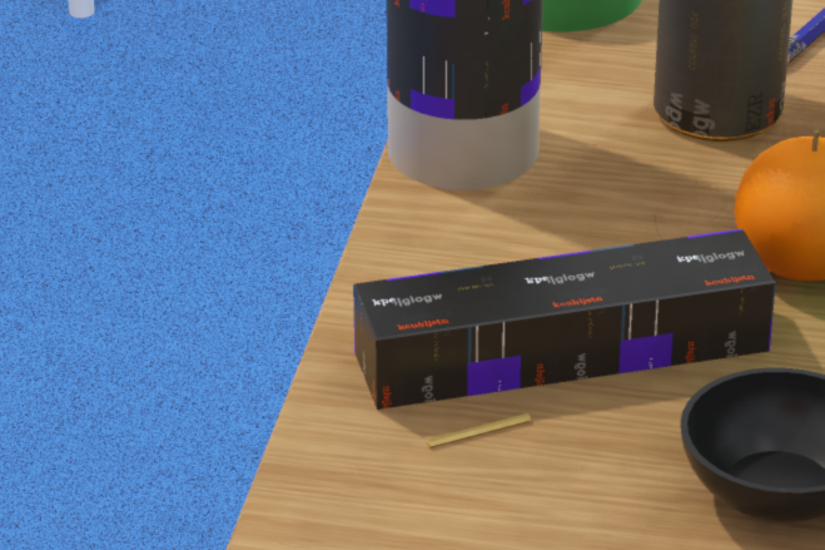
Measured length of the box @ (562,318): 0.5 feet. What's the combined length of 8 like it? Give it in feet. 4 feet
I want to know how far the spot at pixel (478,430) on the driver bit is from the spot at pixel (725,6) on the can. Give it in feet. 0.7 feet
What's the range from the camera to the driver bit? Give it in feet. 3.4 feet
